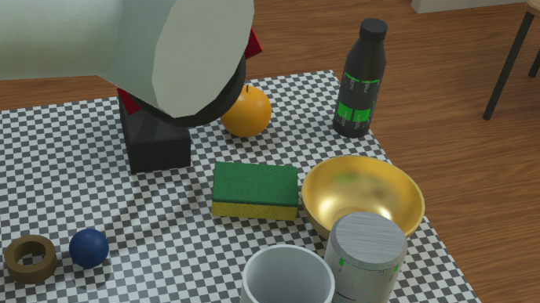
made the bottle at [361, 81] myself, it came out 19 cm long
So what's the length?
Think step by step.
True size ≈ 19.0 cm (your figure)
No estimate is needed, so the answer is 19.0 cm.
